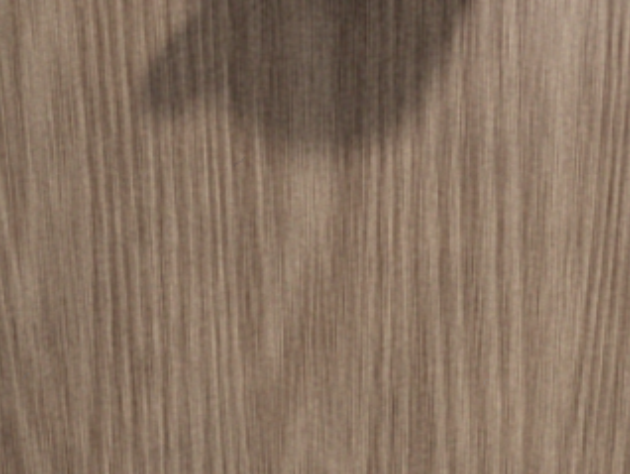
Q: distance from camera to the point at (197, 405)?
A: Its depth is about 25.6 centimeters.
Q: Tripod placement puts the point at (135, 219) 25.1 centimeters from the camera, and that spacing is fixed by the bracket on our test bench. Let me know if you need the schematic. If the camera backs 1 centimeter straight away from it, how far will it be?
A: That would be 26.1 centimeters.
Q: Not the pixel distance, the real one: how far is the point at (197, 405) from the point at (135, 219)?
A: It comes to 6.4 centimeters.
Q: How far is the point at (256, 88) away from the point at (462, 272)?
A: It comes to 8.6 centimeters.
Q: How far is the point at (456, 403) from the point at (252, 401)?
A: 6.8 centimeters
